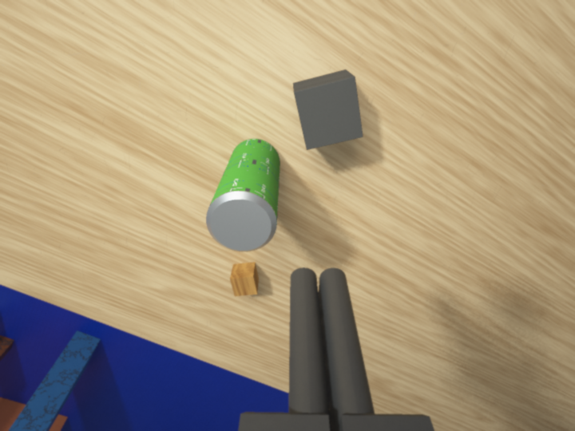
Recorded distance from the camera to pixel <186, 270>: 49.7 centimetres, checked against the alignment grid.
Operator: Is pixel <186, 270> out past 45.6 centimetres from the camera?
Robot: yes
